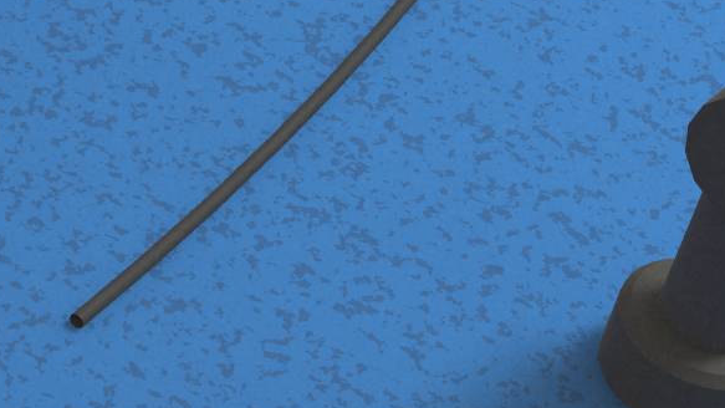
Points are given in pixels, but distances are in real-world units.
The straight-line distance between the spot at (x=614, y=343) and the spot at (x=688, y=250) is 5 cm.
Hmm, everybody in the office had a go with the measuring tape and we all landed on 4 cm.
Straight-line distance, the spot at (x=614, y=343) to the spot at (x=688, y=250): 4 cm.
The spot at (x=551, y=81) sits 131 cm from the camera.
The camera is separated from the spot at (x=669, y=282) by 120 cm.
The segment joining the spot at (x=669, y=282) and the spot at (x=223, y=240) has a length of 13 cm.
